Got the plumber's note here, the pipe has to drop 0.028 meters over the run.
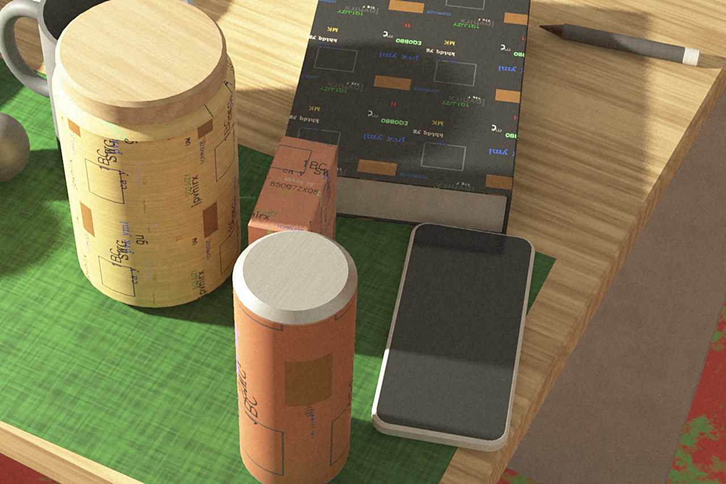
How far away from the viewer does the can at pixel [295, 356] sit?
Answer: 0.652 meters
